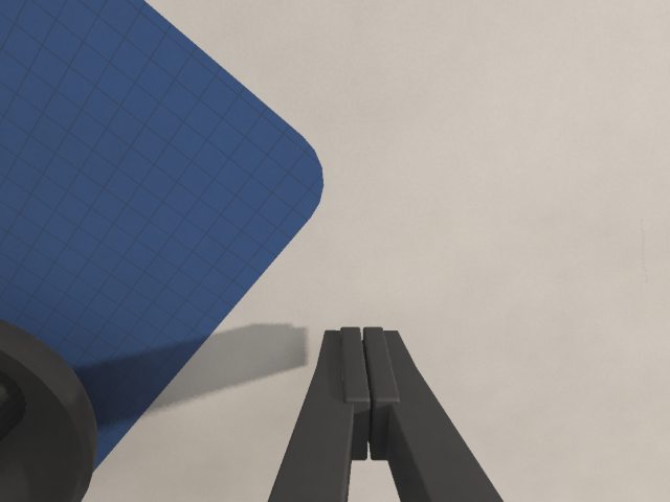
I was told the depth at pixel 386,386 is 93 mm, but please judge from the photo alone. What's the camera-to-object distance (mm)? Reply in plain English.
The distance from the camera to pixel 386,386 is 95 mm.

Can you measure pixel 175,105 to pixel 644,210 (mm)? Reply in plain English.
Taking depth into account, pixel 175,105 and pixel 644,210 are 146 mm apart.

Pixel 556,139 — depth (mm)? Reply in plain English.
Relative to the camera, pixel 556,139 sits at a depth of 119 mm.

